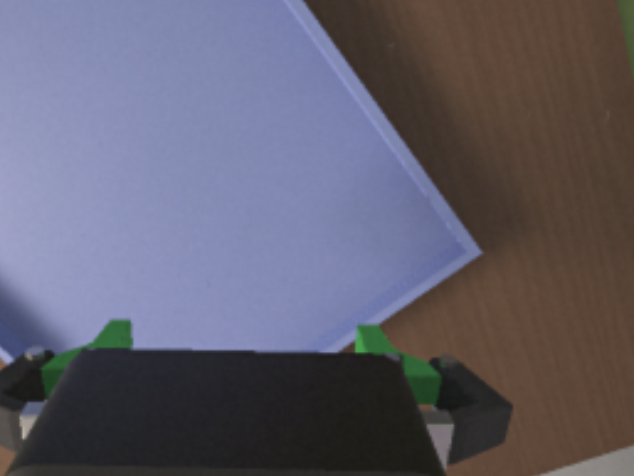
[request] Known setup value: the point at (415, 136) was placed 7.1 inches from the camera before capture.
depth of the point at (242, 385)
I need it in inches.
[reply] 3.1 inches
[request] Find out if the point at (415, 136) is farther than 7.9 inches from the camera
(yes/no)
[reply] no
